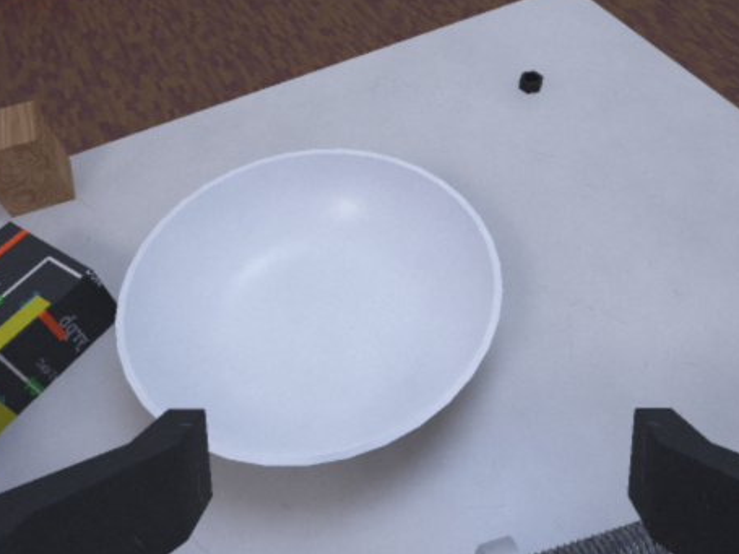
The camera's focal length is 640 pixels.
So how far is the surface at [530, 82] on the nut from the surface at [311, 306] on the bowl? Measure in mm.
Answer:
201 mm.
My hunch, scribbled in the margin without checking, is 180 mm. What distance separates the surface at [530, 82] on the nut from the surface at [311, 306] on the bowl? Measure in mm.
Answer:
201 mm.
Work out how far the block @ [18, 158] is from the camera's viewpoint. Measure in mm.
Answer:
324 mm.
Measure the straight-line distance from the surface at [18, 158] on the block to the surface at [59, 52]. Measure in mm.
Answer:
1381 mm.
